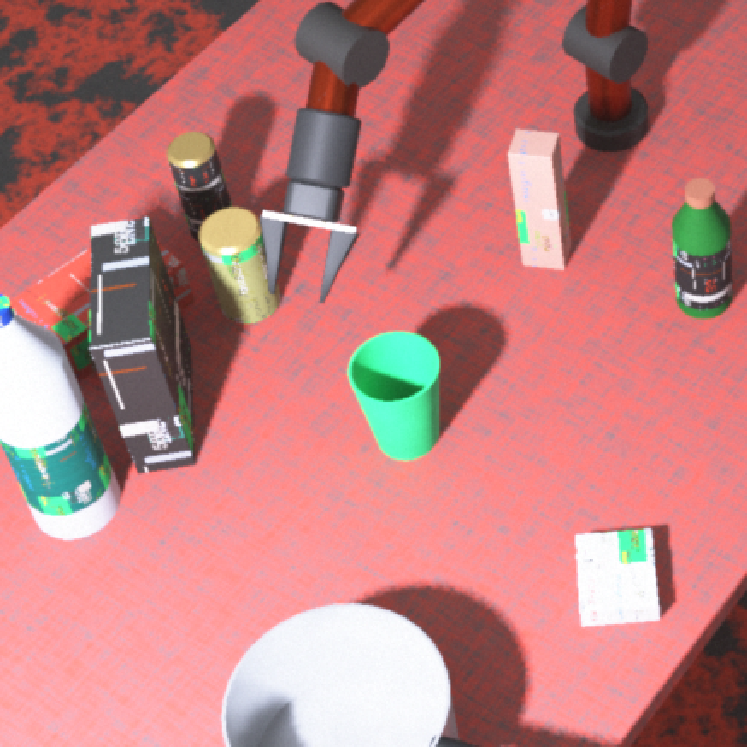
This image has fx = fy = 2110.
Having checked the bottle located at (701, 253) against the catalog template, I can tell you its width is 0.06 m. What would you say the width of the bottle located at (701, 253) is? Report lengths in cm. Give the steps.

Physical span = 6.0 cm (given)
Answer: 6.0 cm
